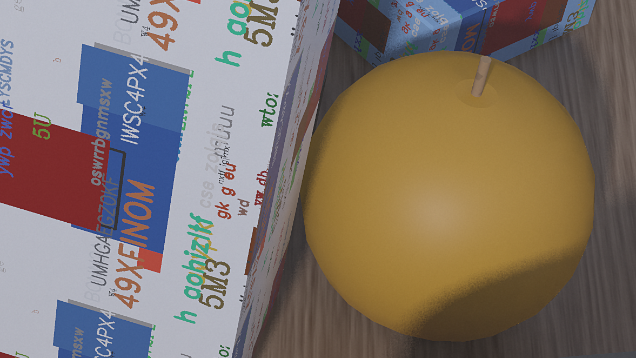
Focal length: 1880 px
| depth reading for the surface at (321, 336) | 18 inches |
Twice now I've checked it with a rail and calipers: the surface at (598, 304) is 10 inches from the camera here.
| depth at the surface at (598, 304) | 10 inches |
